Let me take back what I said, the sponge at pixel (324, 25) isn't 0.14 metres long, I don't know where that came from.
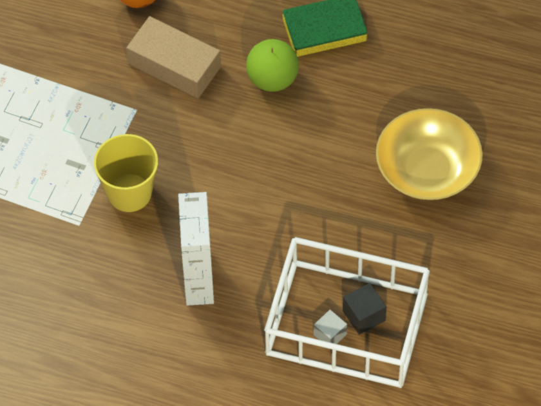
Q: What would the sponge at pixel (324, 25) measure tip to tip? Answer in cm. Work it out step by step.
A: Depth ~ 364.9 cm
Endpoints: (287, 33), (362, 16)
Size in the image = sqrt((362 - 287)**2 + (33 - 16)**2) = 77 px
Focal length ~ 2440 px
Real size = depth * size in the image / focal length = 364.9 * 77 / 2440 = 11.5 cm
